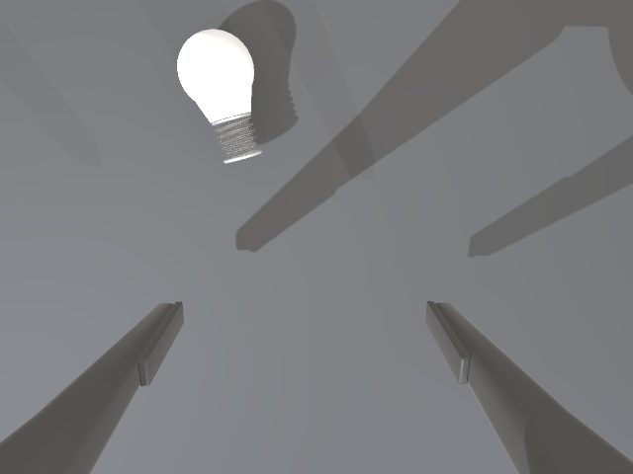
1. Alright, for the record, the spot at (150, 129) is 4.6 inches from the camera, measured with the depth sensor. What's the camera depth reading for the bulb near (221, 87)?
3.9 inches
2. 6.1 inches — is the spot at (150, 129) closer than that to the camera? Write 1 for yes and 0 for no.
1
